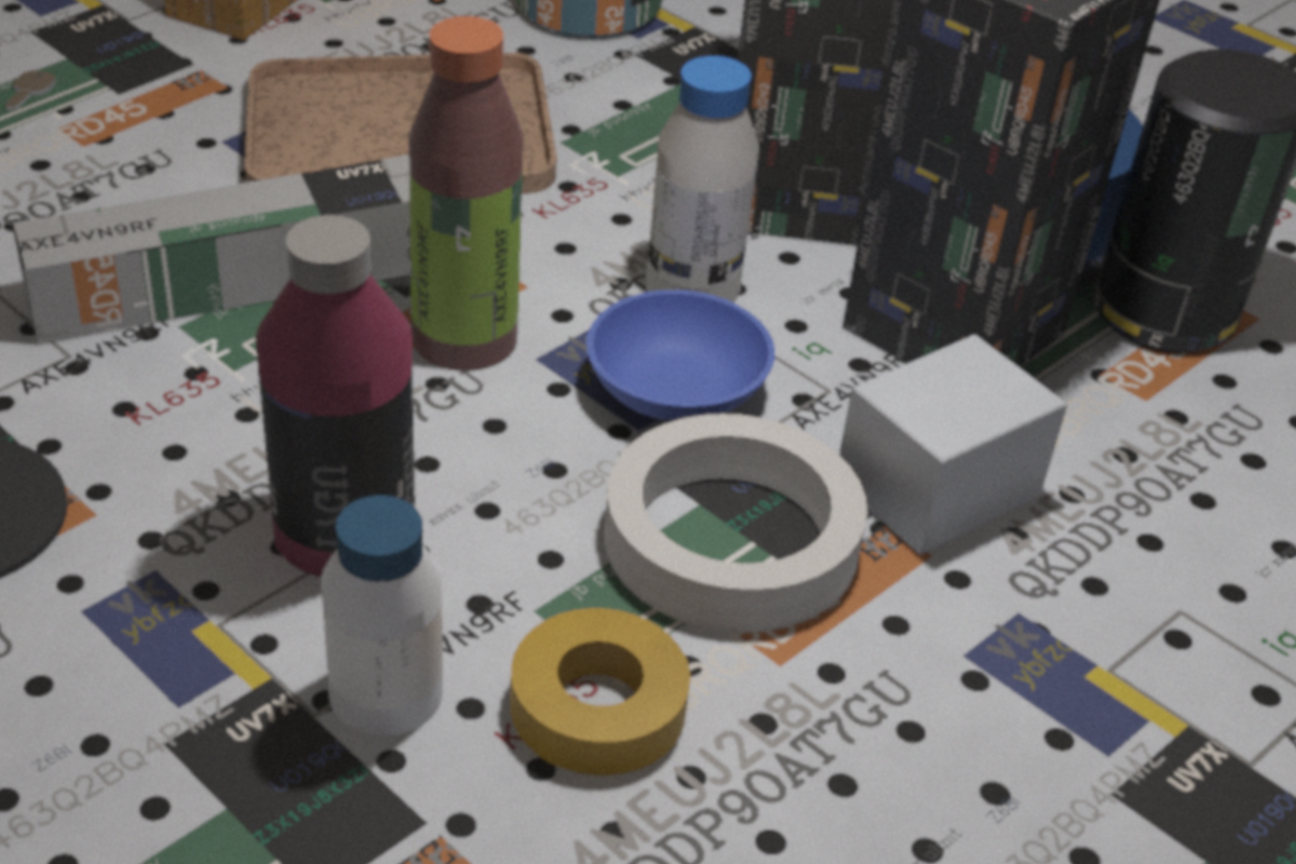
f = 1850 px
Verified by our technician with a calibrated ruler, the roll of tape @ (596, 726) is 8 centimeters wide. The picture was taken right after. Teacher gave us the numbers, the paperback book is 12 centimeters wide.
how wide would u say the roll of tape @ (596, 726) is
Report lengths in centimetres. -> 8 centimeters
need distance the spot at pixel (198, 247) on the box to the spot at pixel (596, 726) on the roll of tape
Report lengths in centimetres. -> 39 centimeters
